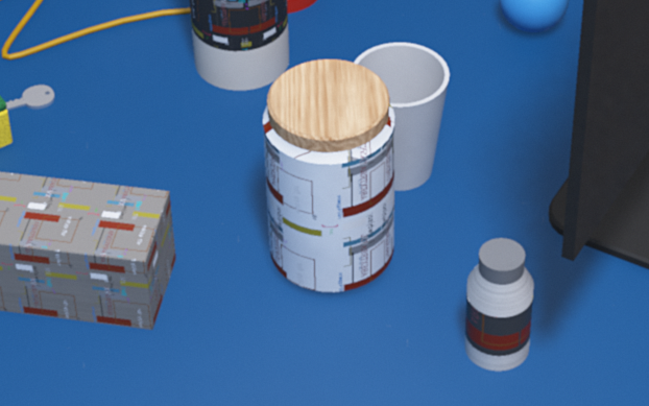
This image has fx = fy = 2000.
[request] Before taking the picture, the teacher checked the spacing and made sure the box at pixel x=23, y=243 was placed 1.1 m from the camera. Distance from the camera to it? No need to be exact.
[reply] 1.1 m
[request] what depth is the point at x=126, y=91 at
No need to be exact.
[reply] 1.3 m
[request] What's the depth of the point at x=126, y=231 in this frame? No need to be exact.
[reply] 1.1 m
